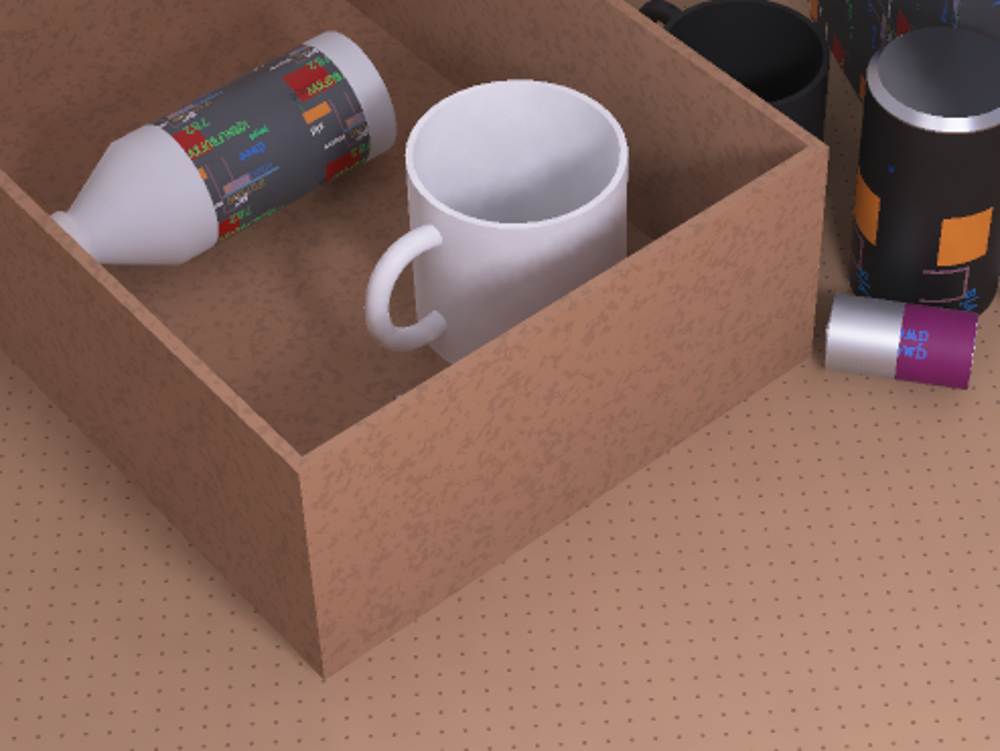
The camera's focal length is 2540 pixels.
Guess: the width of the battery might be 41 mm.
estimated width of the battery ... 31 mm
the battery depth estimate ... 1061 mm
